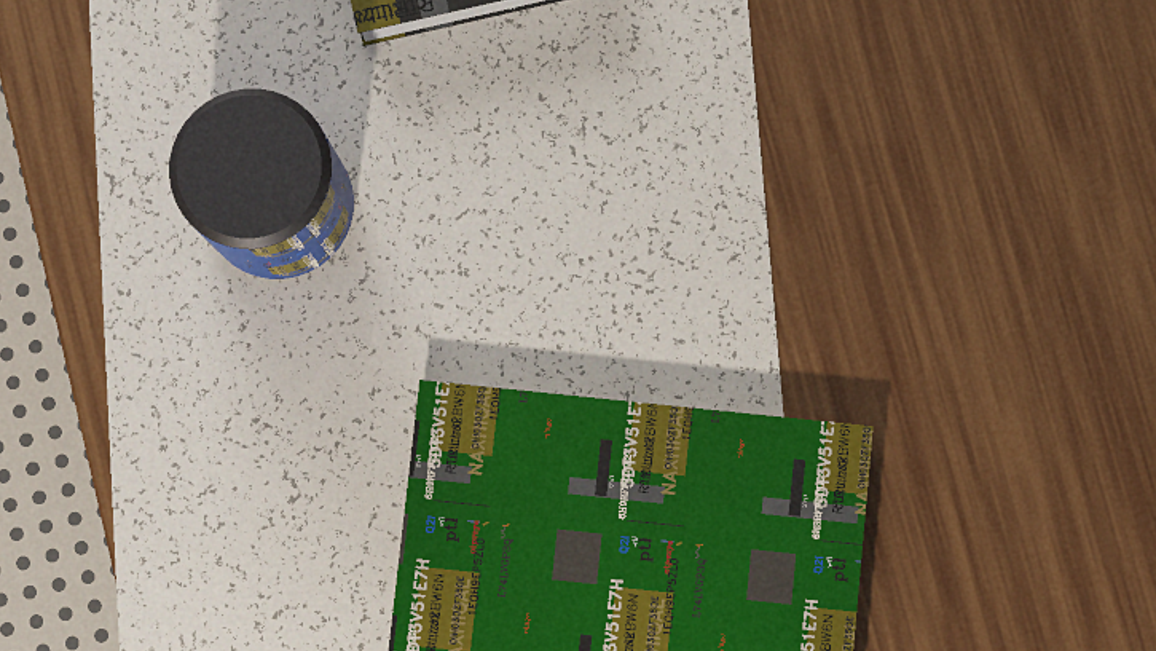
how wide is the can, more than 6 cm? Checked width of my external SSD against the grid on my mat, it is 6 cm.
Yes.
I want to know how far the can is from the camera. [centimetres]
Around 127 cm.
